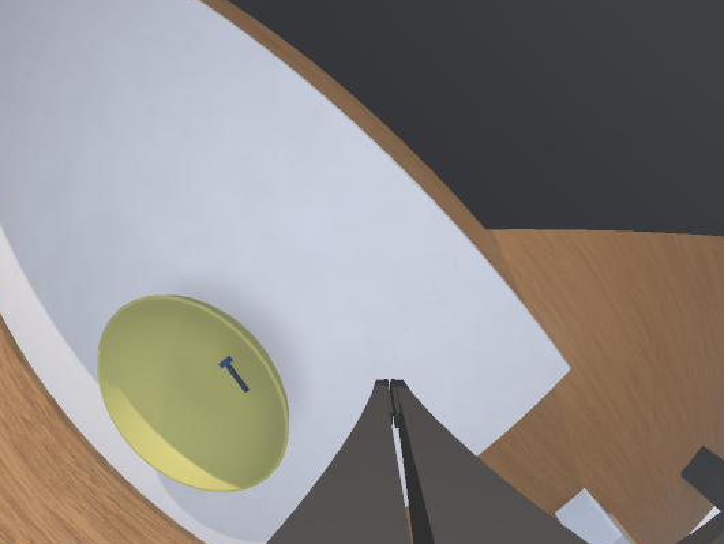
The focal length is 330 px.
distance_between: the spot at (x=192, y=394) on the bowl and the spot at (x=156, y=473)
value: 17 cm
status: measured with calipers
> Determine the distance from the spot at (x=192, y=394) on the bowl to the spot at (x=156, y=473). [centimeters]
17 cm
